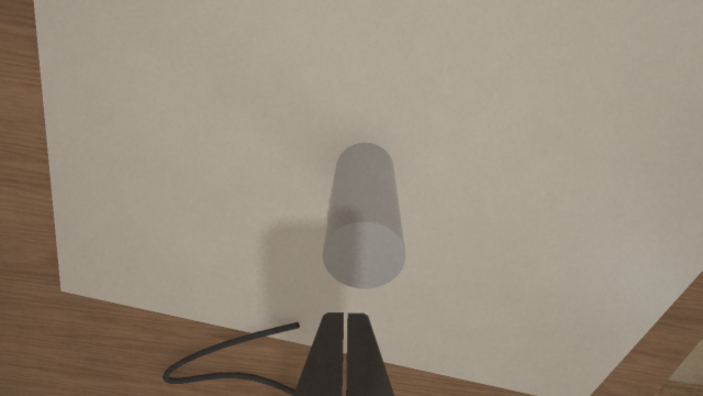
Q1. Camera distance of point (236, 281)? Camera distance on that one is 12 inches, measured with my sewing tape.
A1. The stated value is 12 inches.

